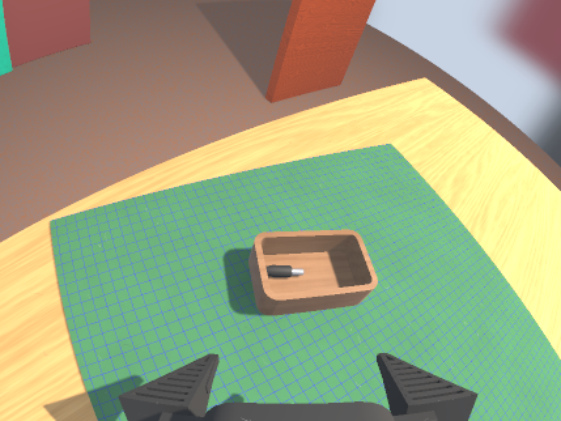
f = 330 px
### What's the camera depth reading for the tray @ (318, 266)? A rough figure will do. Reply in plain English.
Roughly 0.29 m.

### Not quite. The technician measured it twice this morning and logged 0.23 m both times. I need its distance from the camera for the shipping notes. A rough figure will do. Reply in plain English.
The depth is 0.23 m.

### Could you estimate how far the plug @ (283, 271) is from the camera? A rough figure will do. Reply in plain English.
0.21 m from the camera.

